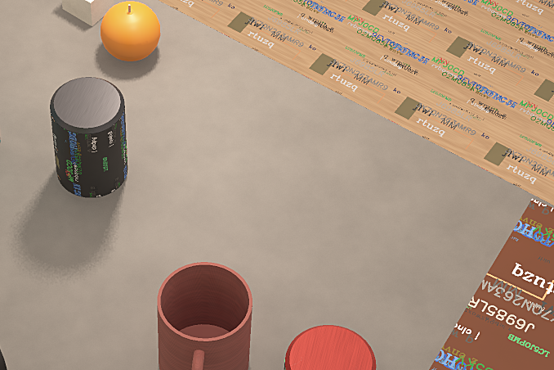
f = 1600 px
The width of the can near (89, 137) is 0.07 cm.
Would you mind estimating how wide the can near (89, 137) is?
I think there's been a mix-up: it looks like 0.07 metres, not 0.07 cm.

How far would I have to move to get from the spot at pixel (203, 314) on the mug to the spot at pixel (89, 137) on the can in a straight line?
0.21 metres

